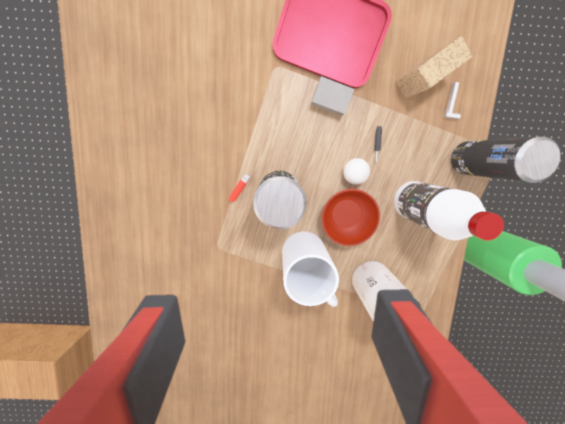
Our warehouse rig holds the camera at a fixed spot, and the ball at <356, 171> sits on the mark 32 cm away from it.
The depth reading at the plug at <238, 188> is 34 cm.
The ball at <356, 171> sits 32 cm from the camera.
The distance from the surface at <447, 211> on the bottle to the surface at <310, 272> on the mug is 18 cm.
